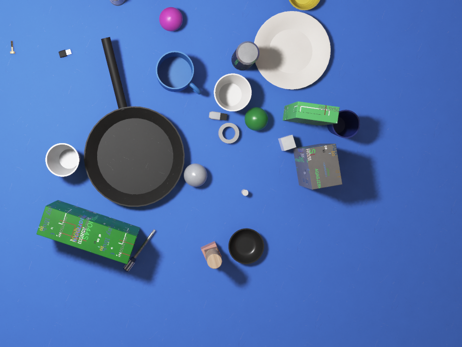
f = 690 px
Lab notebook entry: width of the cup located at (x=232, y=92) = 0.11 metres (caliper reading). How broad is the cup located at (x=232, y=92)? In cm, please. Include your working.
Physical size ≈ 11.0 cm (from the question)
No estimate is needed, so the answer is 11.0 cm.
